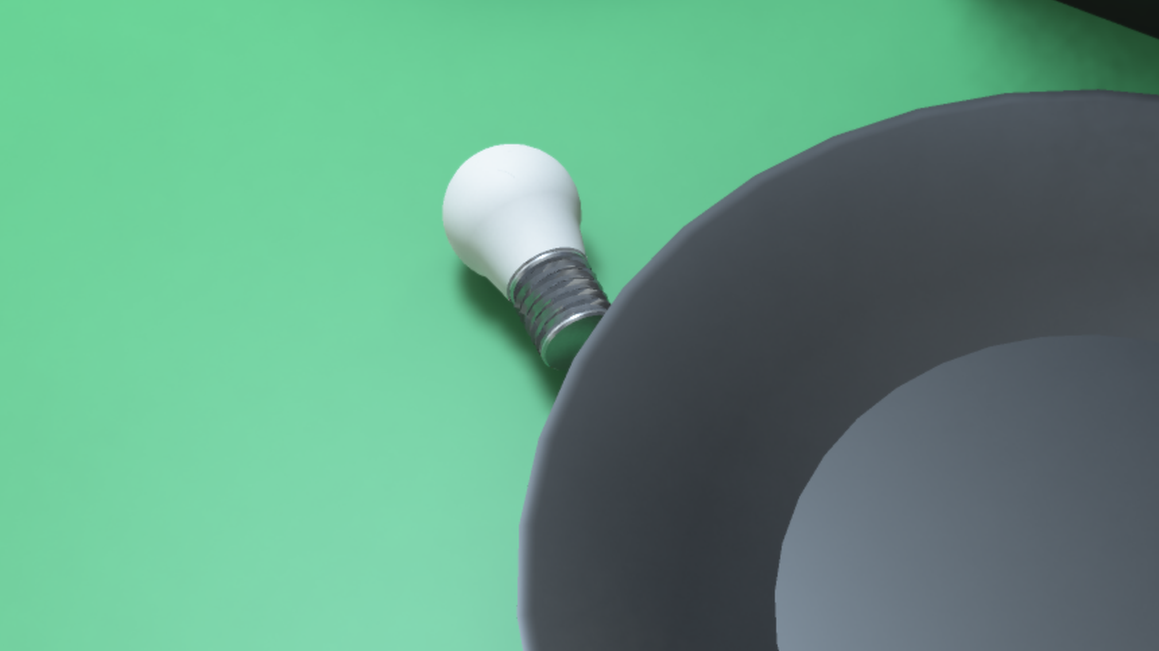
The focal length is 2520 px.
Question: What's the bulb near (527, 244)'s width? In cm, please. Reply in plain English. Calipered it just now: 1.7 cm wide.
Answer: According to the information above, 1.7 cm.

